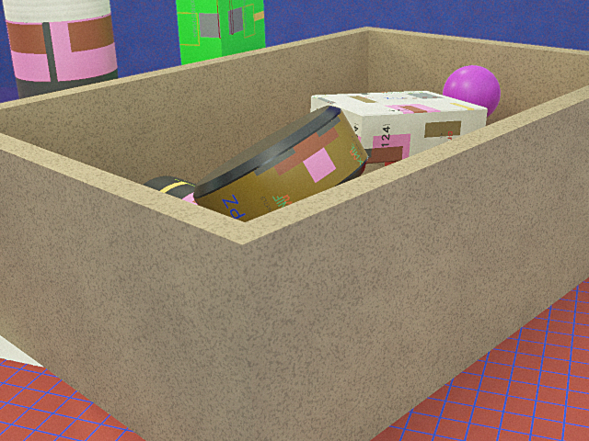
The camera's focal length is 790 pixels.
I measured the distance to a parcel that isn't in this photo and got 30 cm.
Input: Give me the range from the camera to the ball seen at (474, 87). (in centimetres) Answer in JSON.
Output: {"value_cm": 54}
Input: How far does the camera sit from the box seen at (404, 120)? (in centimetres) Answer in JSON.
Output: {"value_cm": 44.8}
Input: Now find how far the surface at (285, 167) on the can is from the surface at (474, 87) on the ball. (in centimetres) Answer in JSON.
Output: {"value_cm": 23.8}
